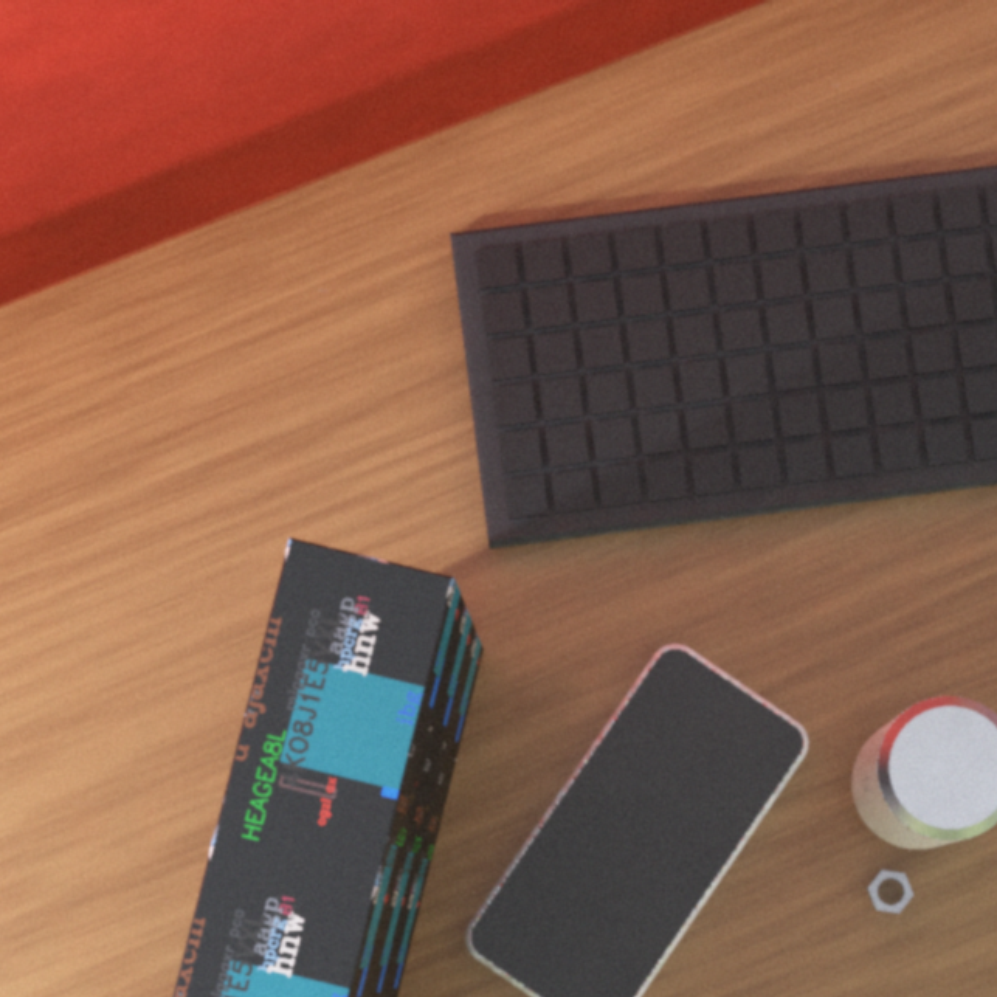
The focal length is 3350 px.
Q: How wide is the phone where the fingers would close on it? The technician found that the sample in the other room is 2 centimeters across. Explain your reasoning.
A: Distance from the camera ≈ 134.8 cm
Opposite edges: (563, 790), (711, 891)
Apparent size = √((711 − 563)² + (891 − 790)²) = 179 px
True size = distance from the camera × apparent size ÷ focal length = 134.8 × 179 ÷ 3350 = 7.2 cm
